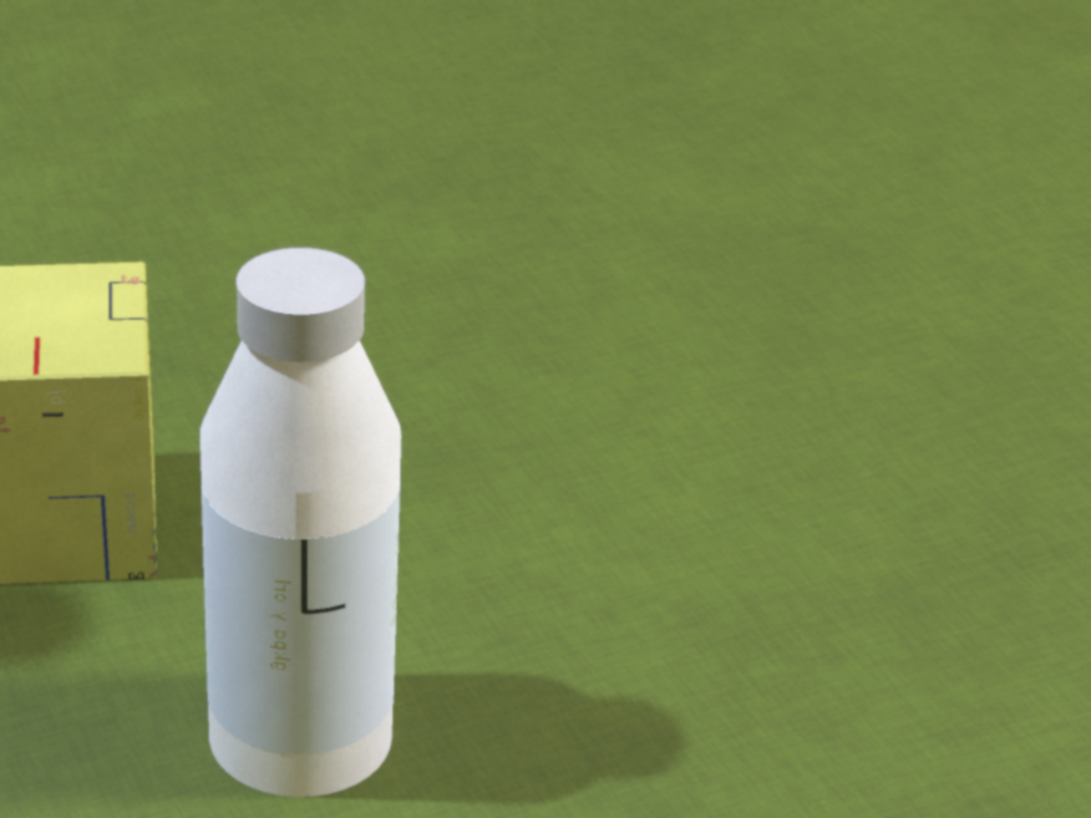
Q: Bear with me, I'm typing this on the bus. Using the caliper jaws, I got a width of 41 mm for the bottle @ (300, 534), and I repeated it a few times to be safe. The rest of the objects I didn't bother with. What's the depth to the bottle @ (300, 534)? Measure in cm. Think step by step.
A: True size = 4.1 cm, as given
Edges: (203, 522), (397, 522)
Size in the image = 397 - 203 = 194 px
Focal length ≈ 2460 px
Distance from the camera = focal length · true size / size in the image = 2460 · 4.1 / 194 = 52.0 cm
